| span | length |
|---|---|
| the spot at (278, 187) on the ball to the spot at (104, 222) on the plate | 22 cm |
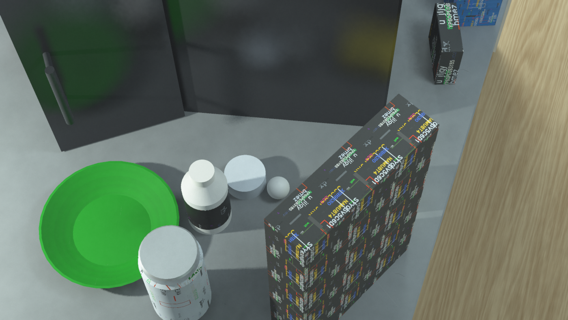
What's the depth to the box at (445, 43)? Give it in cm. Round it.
120 cm
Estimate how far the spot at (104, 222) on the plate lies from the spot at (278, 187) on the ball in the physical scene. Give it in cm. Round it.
22 cm
